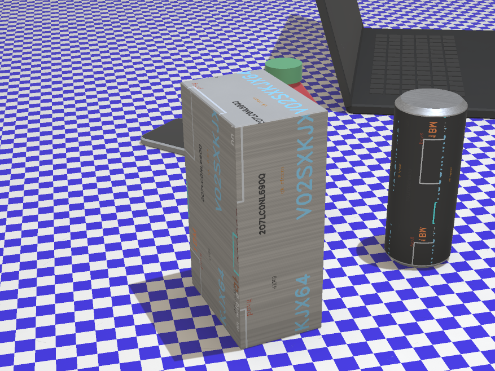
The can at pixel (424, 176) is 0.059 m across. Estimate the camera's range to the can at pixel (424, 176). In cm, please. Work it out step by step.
Actual size = 5.9 cm (as stated)
Opposite edges: (389, 174), (458, 182)
Size in the image = √((458 - 389)² + (182 - 174)²) = 69 px
Focal length ≈ 820 px
Depth = focal length · actual size / size in the image = 820 · 5.9 / 69 = 70.1 cm
